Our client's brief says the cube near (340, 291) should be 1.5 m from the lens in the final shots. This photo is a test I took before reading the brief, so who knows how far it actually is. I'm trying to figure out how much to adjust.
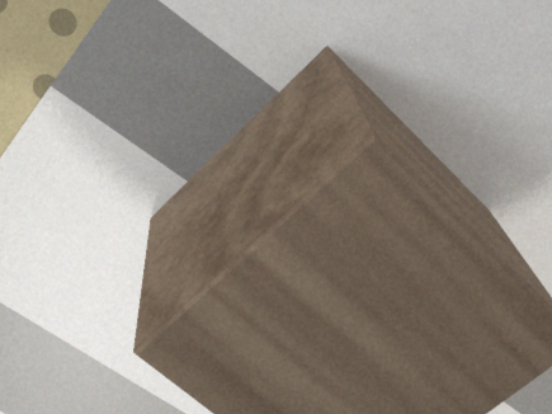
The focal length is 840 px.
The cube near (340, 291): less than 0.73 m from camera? Yes
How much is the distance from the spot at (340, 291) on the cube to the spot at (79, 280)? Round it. 0.06 m
